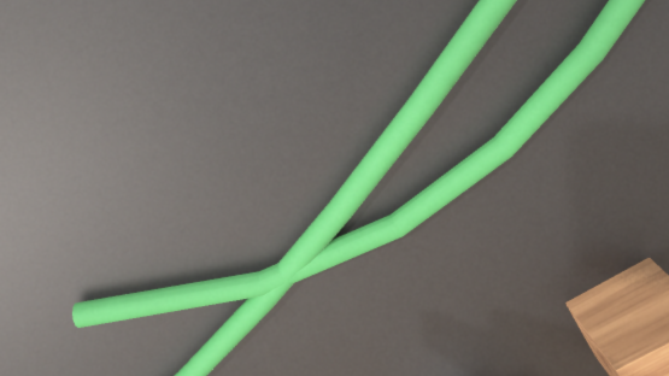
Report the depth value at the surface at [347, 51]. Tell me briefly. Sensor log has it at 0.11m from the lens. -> You said it's 0.11m.
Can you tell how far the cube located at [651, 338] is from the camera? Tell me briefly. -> The depth is 0.128m.
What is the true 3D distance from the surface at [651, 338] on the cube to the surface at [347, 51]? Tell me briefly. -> Straight line: 0.094m.
